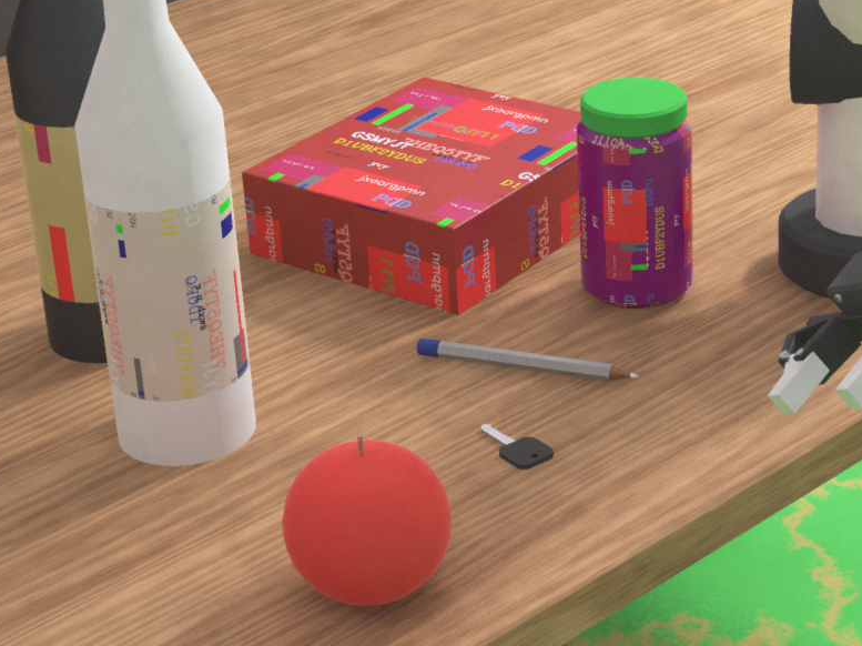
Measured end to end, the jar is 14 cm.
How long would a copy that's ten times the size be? 140 cm
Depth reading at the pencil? 127.4 cm
